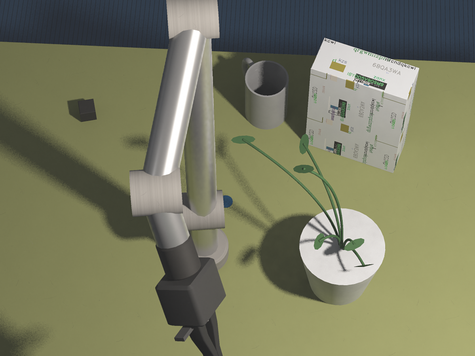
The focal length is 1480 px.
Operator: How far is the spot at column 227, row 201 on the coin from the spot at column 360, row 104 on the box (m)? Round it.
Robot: It's about 0.3 metres.
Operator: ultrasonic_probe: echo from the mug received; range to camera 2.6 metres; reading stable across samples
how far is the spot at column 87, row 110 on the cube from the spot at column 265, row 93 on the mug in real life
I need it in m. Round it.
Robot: It comes to 0.3 metres.
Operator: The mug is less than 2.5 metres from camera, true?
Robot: no
